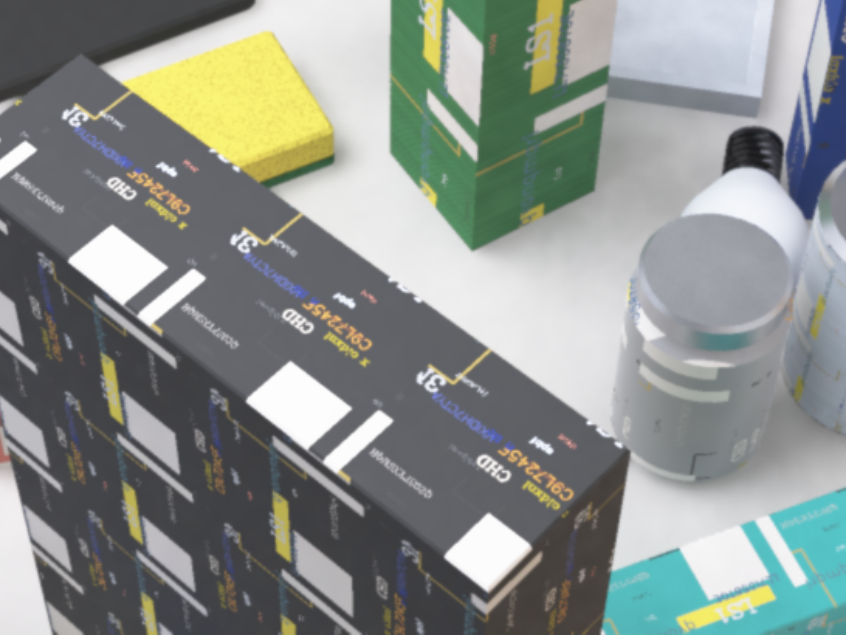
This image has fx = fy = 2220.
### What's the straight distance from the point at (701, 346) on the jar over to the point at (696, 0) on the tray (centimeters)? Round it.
Roughly 29 centimetres.

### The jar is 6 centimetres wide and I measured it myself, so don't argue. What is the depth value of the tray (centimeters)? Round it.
Roughly 106 centimetres.

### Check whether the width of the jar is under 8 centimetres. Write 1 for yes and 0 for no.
1

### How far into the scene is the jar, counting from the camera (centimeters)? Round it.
Roughly 82 centimetres.

